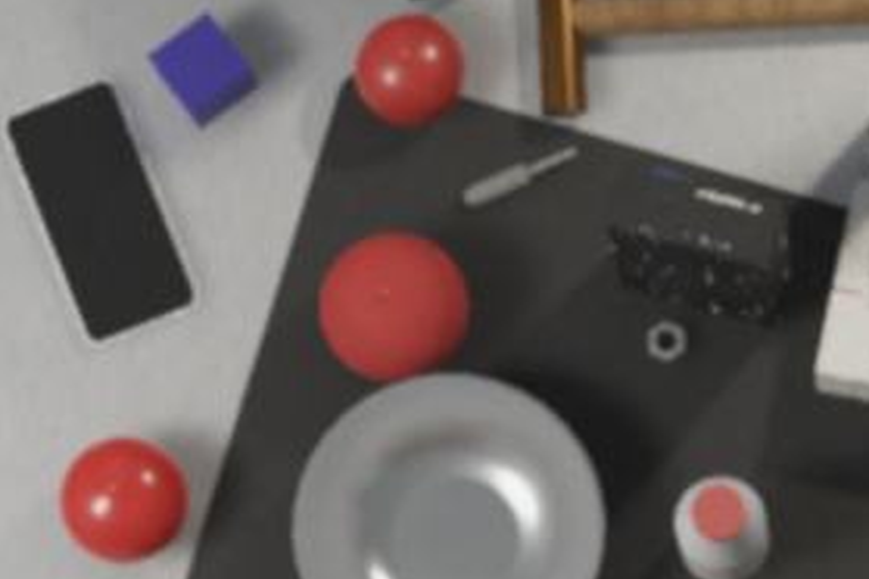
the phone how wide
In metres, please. 0.07
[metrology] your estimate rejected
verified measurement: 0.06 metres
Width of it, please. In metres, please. 0.06
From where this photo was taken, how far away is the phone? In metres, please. 2.64
